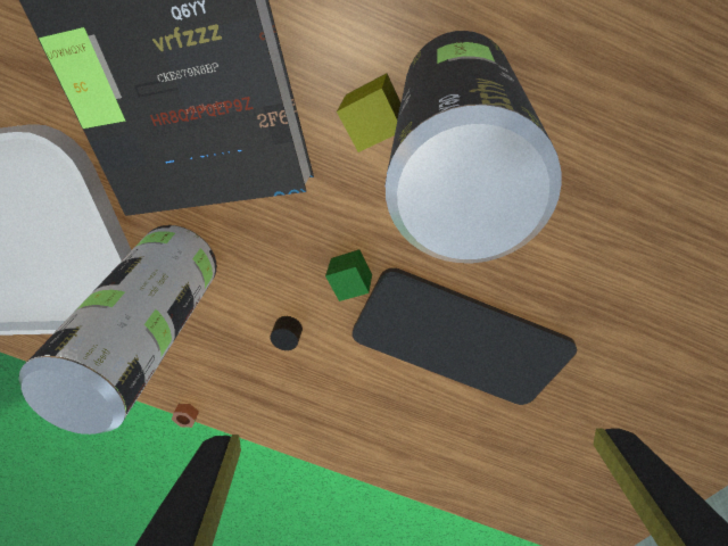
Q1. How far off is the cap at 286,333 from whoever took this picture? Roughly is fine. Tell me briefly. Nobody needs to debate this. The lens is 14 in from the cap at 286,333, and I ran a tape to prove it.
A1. 14 in, going by the figure you gave.

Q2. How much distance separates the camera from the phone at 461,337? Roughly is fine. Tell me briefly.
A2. The camera is 14 in from the phone at 461,337.

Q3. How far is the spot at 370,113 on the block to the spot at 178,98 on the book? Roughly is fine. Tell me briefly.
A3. It comes to 4 in.

